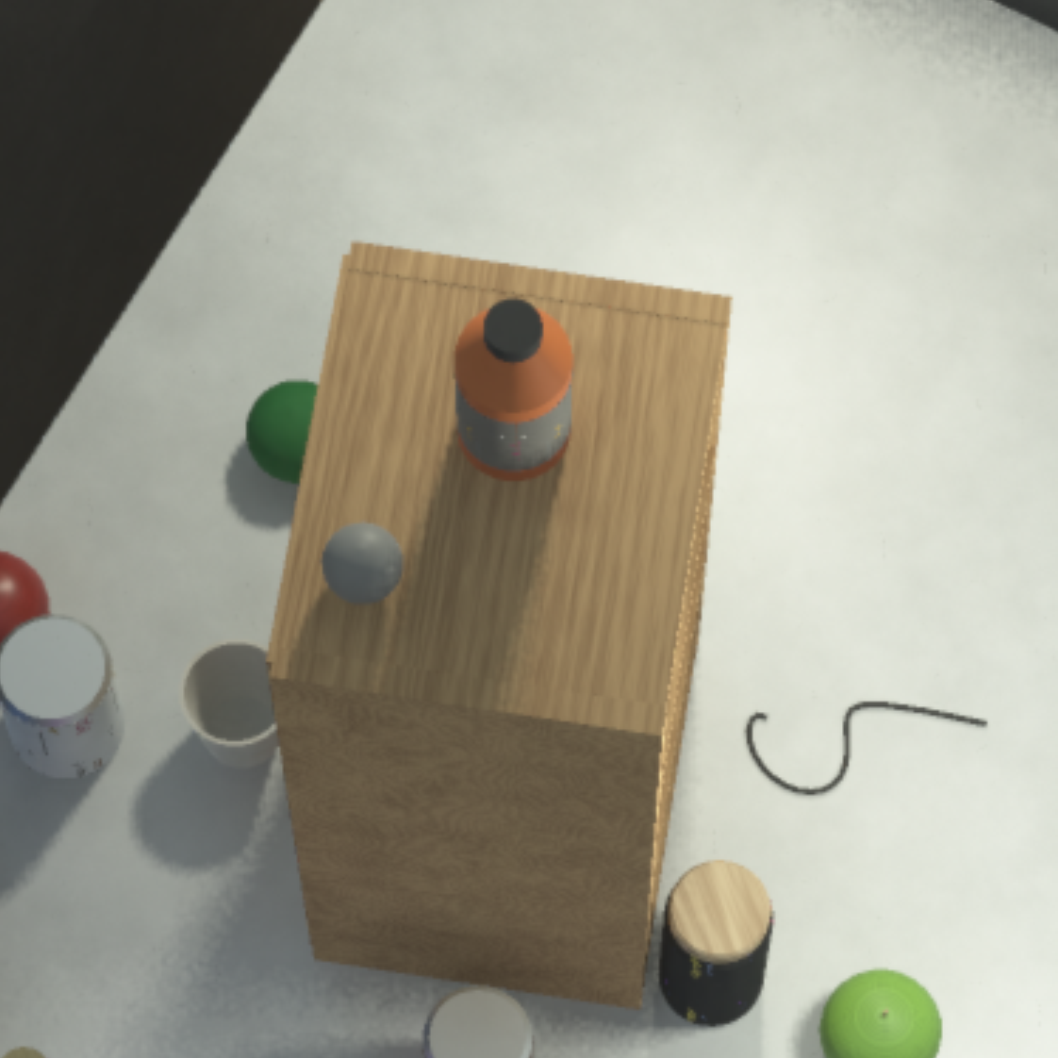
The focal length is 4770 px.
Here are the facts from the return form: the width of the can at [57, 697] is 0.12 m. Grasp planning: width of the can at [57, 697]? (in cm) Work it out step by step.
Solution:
True size = 12.0 cm (as stated)
So the width is 12.0 cm.
